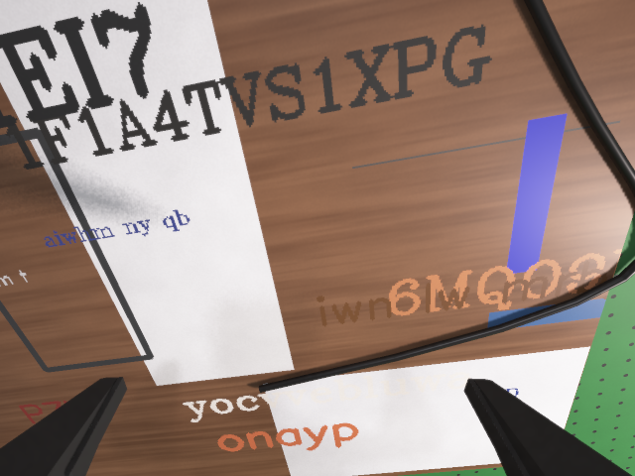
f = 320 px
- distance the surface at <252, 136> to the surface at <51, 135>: 2.8 inches
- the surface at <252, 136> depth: 4.4 inches
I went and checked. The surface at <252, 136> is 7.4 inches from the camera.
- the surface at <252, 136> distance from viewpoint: 7.4 inches
